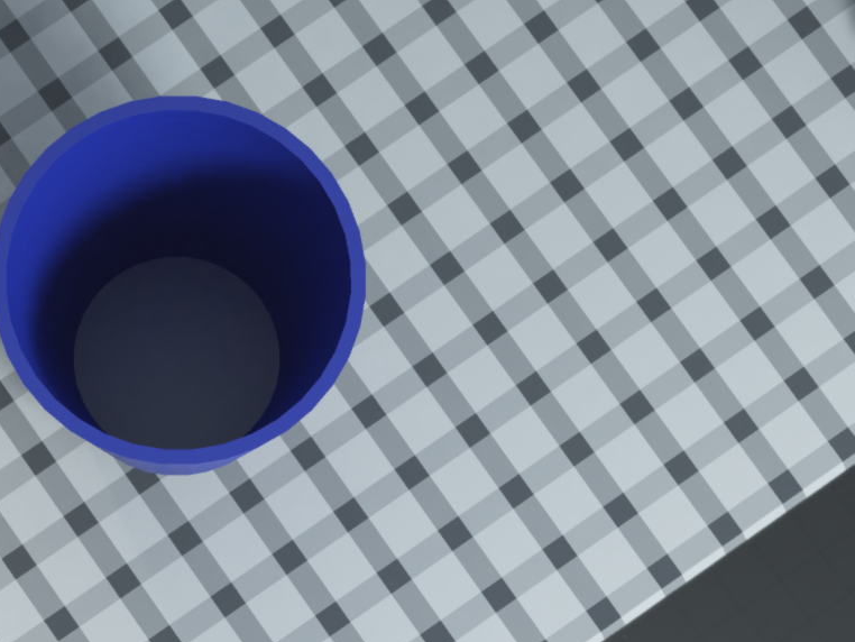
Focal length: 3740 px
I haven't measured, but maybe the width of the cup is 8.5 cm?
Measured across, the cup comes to 7.5 cm.
